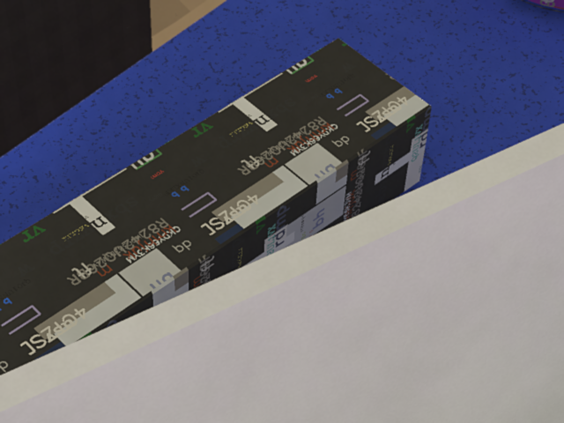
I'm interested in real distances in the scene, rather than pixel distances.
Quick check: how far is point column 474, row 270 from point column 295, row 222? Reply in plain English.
Somewhere around 6.6 inches.
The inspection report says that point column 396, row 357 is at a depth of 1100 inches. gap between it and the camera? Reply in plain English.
I think there's been a mix-up: it looks like 11.7 inches, not 1100 inches.
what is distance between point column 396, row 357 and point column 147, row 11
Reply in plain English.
30.8 inches or so.
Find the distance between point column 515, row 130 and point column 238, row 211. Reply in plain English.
I'd say 5.2 inches.
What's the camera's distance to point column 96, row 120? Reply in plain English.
About 20.2 inches from the camera.
